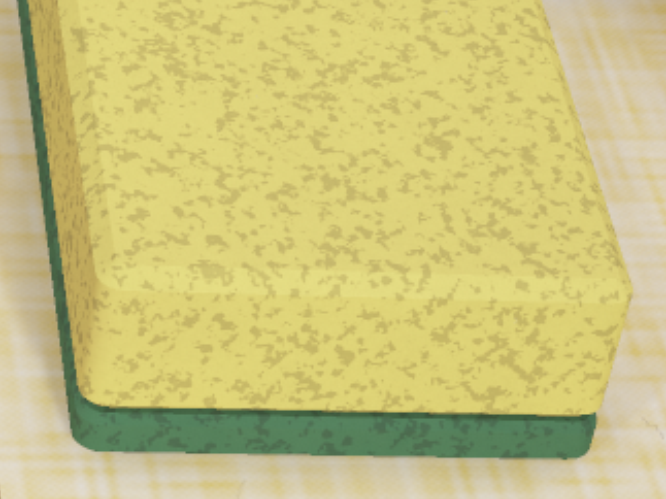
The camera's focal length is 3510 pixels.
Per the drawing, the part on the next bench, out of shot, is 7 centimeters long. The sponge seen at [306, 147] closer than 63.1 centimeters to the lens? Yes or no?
Yes.
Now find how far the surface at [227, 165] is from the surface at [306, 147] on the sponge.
1 centimeter.
